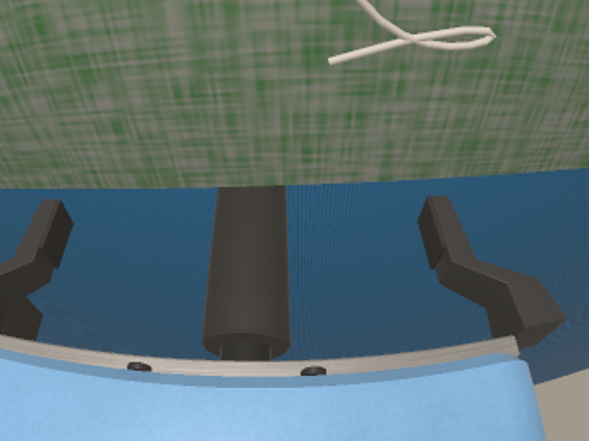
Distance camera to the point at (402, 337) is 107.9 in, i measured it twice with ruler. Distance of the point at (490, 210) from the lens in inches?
65.9 in
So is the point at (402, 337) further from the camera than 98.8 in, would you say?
yes
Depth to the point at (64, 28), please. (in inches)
8.3 in
